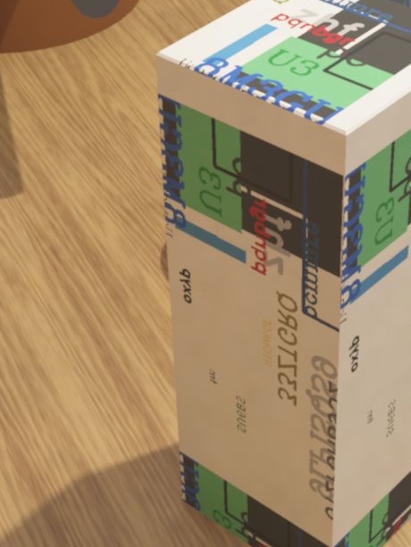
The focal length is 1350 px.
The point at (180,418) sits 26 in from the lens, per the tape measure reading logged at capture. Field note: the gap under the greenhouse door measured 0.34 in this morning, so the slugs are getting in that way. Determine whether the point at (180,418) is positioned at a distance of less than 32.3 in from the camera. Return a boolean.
True
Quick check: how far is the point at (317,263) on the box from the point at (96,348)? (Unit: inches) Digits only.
11.3
